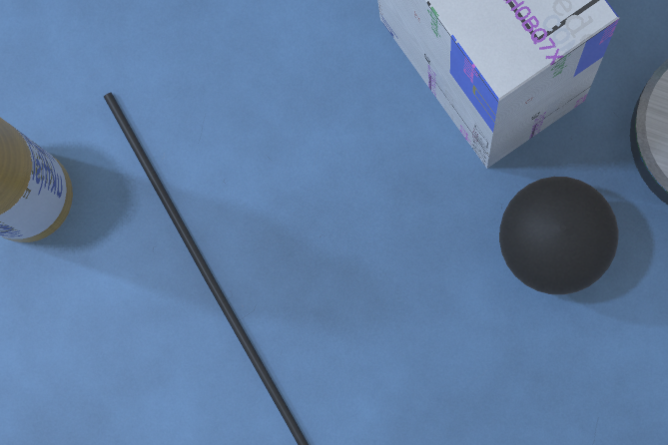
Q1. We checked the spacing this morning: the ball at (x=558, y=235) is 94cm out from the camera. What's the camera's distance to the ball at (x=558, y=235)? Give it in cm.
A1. That's 94cm.

